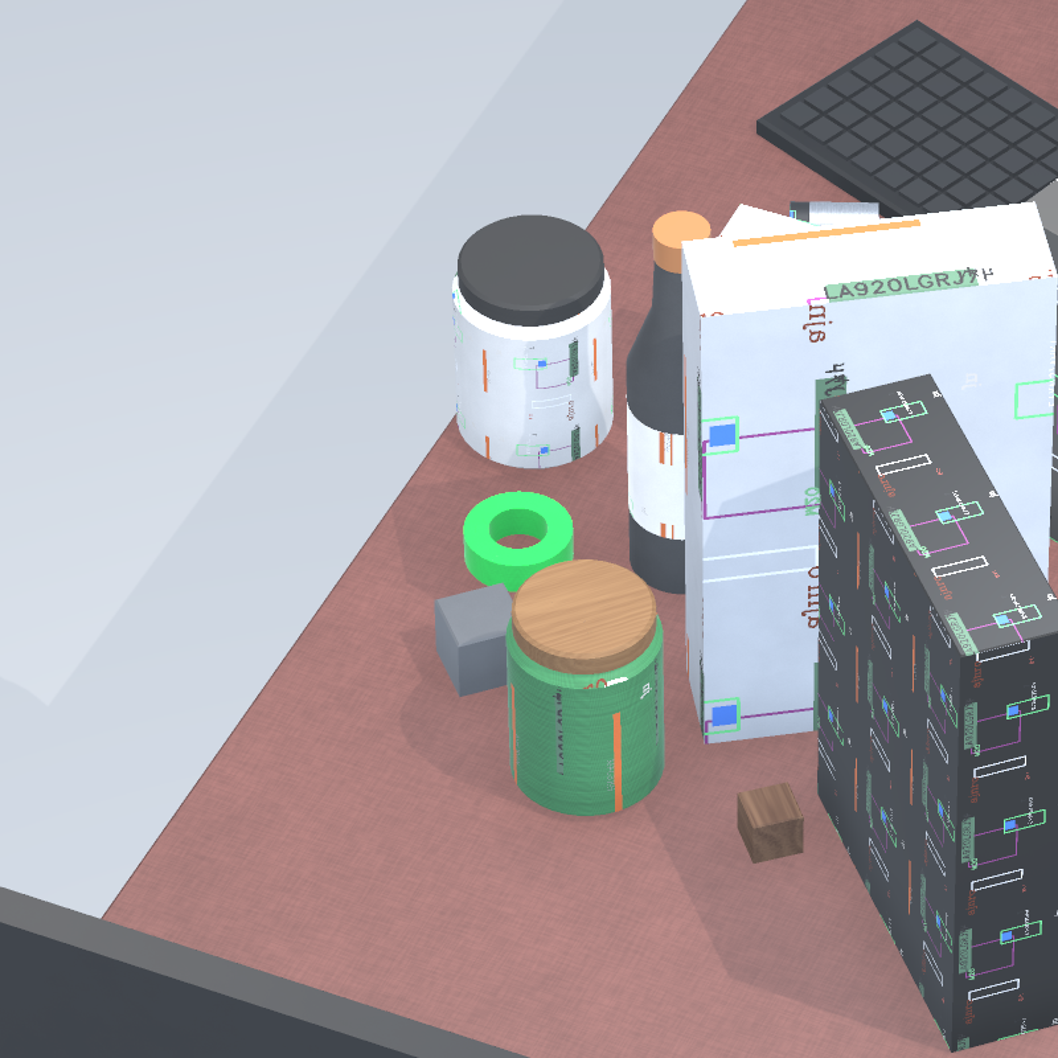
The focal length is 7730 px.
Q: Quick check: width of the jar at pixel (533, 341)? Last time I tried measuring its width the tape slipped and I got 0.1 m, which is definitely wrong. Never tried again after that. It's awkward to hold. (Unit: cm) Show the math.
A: Depth ≈ 416.3 cm
Edges: (453, 344), (611, 339)
Size in the image = √((611 - 453)² + (344 - 339)²) = 158 px
Real size = depth · size in the image / focal length = 416.3 · 158 / 7730 = 8.5 cm
